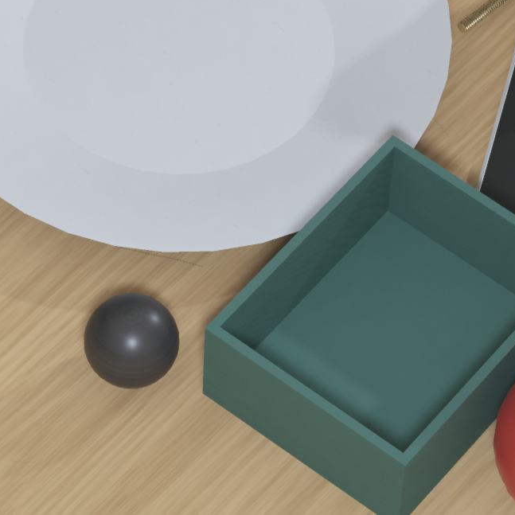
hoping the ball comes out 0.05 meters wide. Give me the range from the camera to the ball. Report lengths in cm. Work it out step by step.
Real size ≈ 4.2 cm
Opposite edges: (83, 341), (178, 341)
Apparent size = 178 − 83 = 95 px
Focal length ≈ 3620 px
Depth = focal length × real size ÷ apparent size = 3620 × 4.2 ÷ 95 = 160.0 cm
